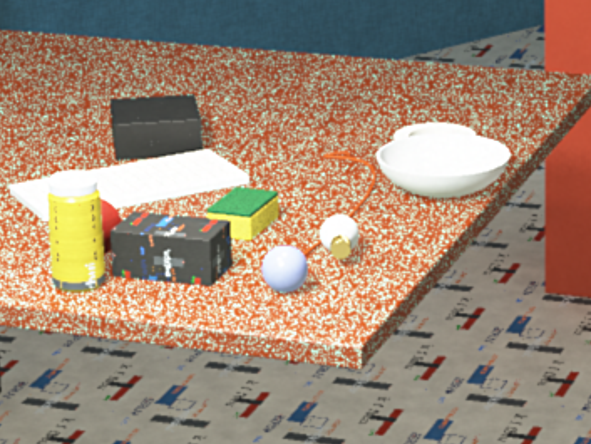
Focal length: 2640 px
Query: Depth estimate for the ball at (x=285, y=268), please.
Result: It's 3.2 m away.
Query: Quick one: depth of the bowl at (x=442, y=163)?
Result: It's roughly 3.64 m from the lens.
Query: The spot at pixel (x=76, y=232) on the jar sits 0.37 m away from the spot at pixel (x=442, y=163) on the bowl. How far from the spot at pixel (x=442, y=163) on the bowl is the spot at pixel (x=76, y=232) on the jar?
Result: That's given as 0.37 m.
